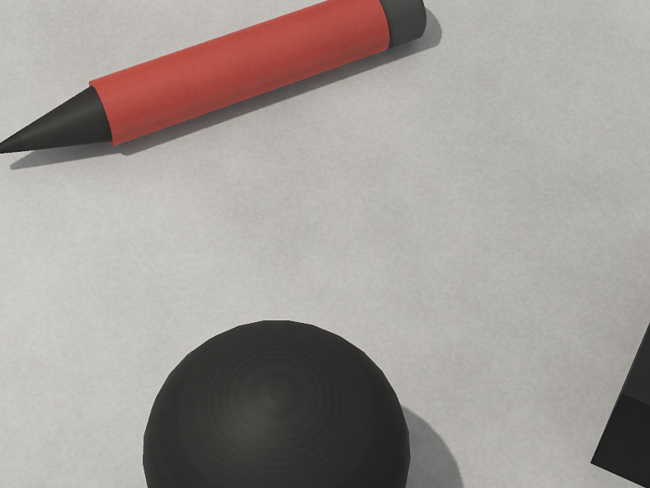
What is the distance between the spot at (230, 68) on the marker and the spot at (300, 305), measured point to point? 47 mm
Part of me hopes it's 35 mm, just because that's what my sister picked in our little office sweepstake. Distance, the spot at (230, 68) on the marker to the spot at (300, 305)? 47 mm
